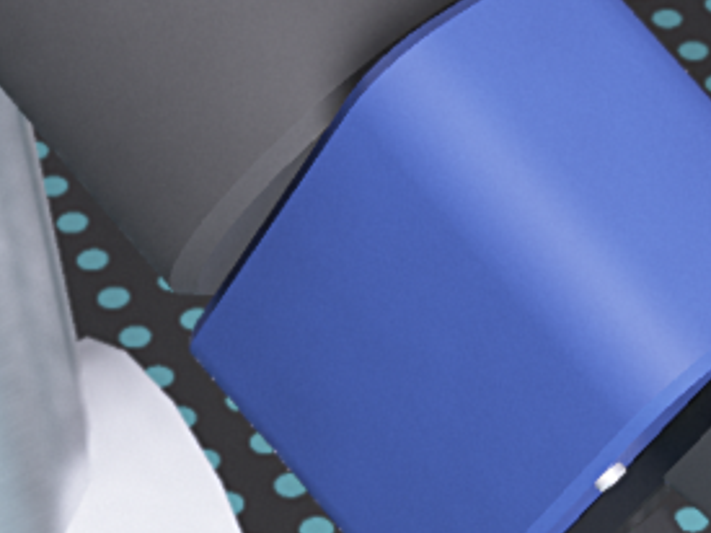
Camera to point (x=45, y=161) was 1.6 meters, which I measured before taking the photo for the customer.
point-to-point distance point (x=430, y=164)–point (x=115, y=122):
0.068 meters.
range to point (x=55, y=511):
1.137 meters.
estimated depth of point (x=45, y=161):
1.6 meters.
